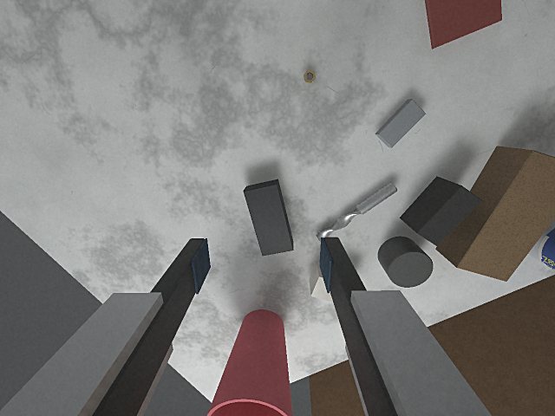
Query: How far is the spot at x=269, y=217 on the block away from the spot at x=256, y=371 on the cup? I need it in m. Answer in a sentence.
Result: The direct distance between the spot at x=269, y=217 on the block and the spot at x=256, y=371 on the cup works out to 0.145 m.
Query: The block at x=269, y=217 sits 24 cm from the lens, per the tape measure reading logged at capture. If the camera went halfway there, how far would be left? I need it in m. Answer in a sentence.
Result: That comes to 0.12 m.
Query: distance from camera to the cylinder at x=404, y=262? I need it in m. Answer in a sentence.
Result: Relative to the camera, the cylinder at x=404, y=262 sits at a depth of 0.236 m.
